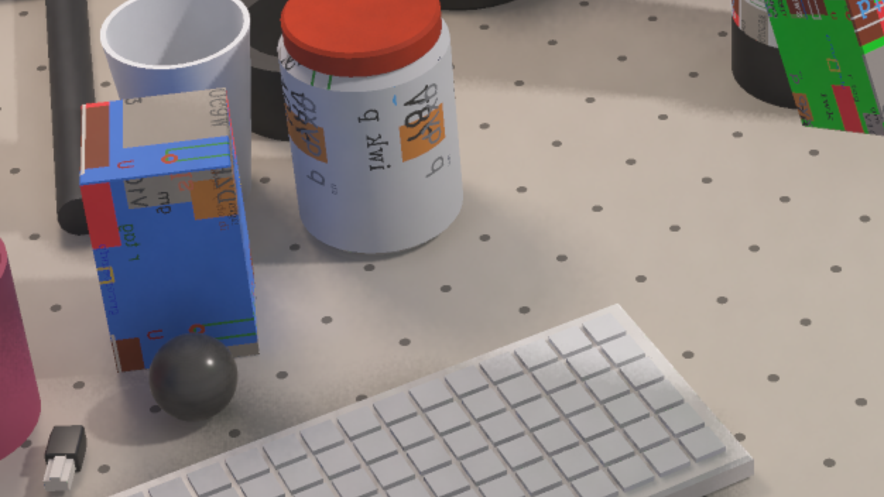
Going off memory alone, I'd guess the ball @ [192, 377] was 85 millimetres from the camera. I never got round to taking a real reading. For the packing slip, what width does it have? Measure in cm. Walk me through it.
Distance from the camera ≈ 114.8 cm
Edges: (148, 377), (237, 377)
Apparent size = 237 - 148 = 89 px
Focal length ≈ 2390 px
Actual size = distance from the camera · apparent size / focal length = 114.8 · 89 / 2390 = 4.3 cm
